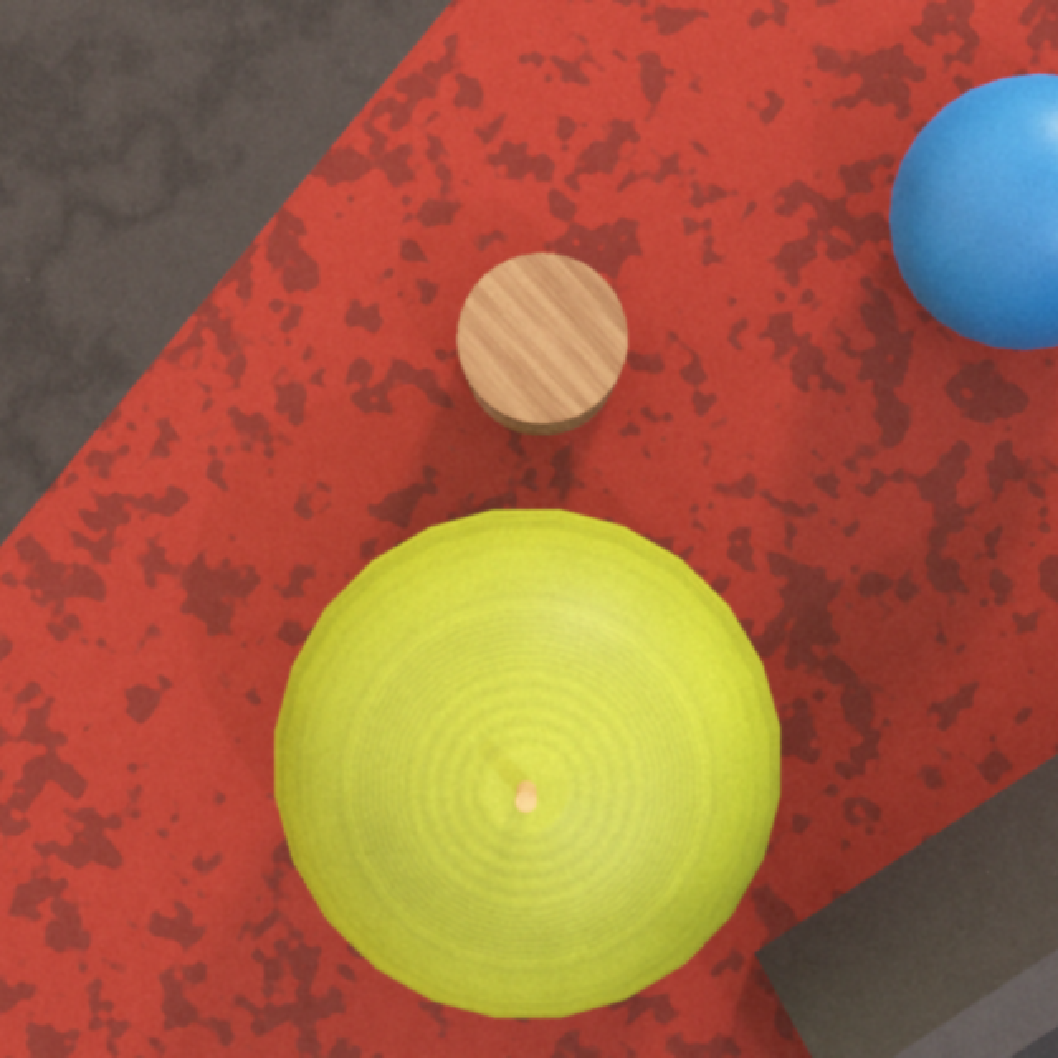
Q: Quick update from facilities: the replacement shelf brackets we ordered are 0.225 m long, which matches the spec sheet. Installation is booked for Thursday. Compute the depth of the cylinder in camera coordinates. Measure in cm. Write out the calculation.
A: Physical size ≈ 2.6 cm
Endpoints: (465, 369), (623, 317)
Size in the image = √((623 - 465)² + (369 - 317)²) = 166 px
Focal length ≈ 1640 px
Distance = focal length · physical size / size in the image = 1640 · 2.6 / 166 = 25.7 cm
